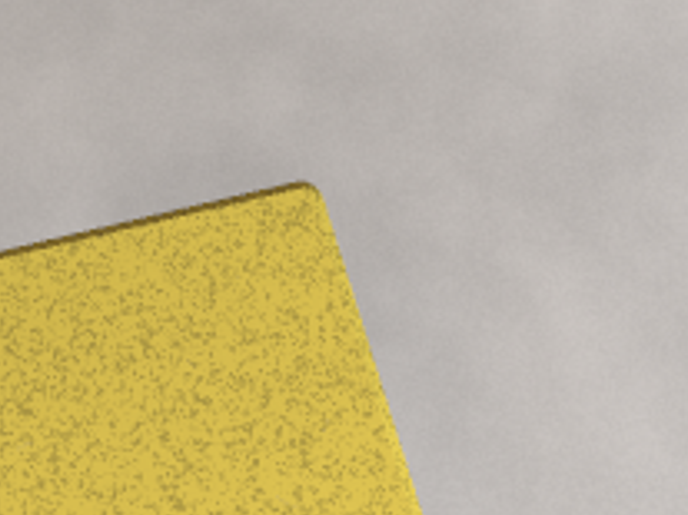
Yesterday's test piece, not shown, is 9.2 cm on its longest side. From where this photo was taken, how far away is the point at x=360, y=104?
The depth is 22.2 cm.
